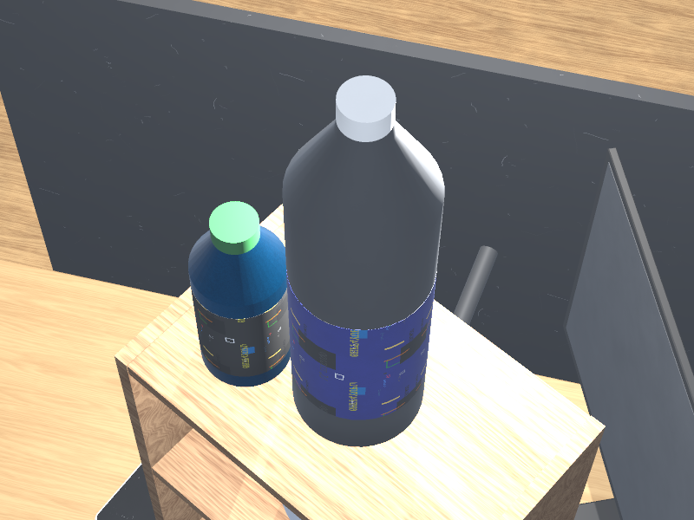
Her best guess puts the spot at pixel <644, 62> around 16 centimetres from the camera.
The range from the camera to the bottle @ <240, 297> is 93 centimetres.
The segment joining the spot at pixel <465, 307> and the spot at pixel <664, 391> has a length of 47 centimetres.
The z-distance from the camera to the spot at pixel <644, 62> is 300 centimetres.
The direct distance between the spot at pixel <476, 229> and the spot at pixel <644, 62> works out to 123 centimetres.
